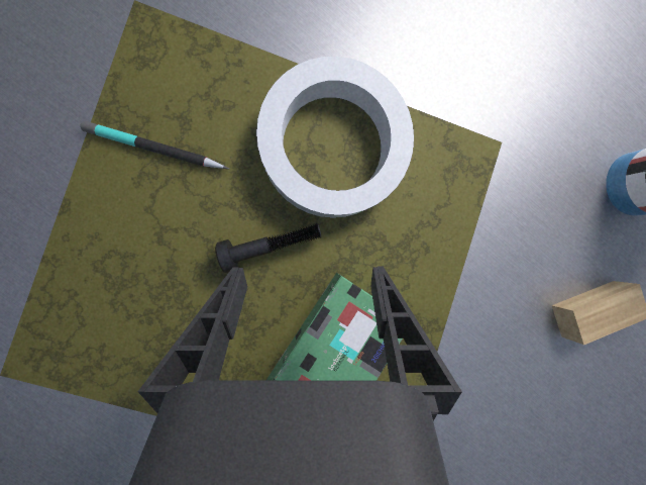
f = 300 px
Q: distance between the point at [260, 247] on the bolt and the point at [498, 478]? 26.6cm
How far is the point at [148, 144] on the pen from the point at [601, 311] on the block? 35.8cm
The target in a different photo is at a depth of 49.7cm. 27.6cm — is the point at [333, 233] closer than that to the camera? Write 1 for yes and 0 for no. 1
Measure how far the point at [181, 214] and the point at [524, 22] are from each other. 31.4cm
